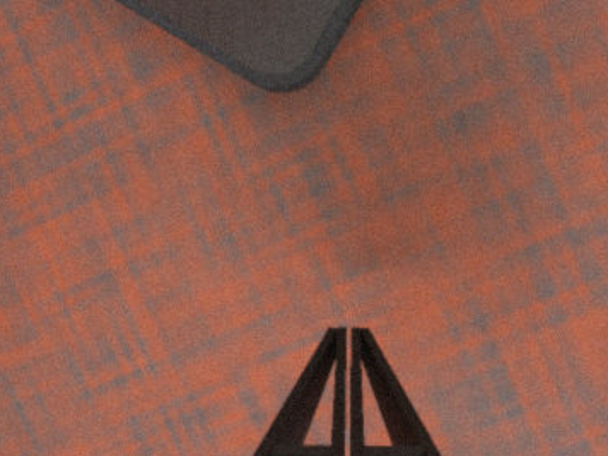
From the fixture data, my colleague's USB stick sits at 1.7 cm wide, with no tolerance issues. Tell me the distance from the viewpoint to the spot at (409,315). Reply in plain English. Seen from the camera, the spot at (409,315) lies at a depth of 10.1 cm.
